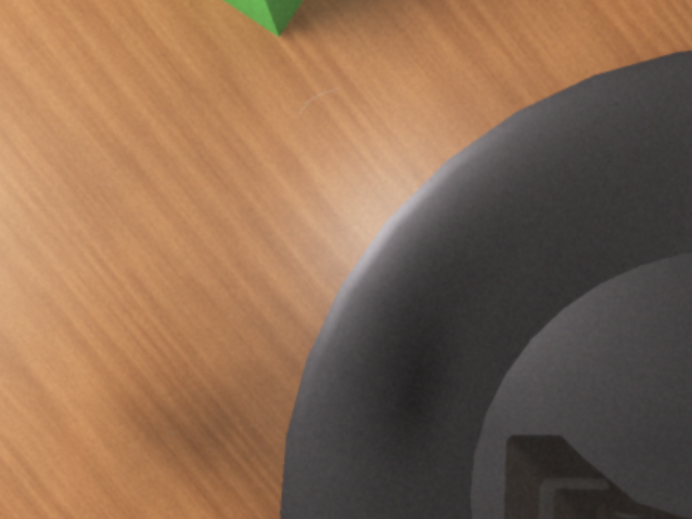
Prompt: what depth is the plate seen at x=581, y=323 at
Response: The camera is separated from the plate seen at x=581, y=323 by 0.181 meters.

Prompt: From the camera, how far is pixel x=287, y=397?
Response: The scene depth at pixel x=287, y=397 is 0.186 meters.

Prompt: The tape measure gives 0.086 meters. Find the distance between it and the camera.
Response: Measured from the camera, pixel x=287, y=397 is 0.086 meters away.

